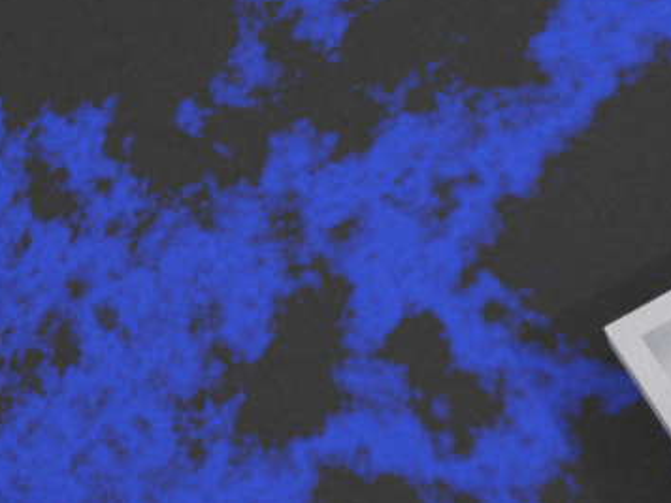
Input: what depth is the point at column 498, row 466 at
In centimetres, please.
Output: 24.2 cm
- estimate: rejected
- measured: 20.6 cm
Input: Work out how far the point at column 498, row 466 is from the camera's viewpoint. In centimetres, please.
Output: 20.6 cm
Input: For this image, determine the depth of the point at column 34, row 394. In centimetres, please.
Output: 26.5 cm
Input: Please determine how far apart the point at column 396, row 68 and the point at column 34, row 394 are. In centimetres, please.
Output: 15.6 cm
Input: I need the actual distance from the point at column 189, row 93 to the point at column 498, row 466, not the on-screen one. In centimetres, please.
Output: 15.7 cm
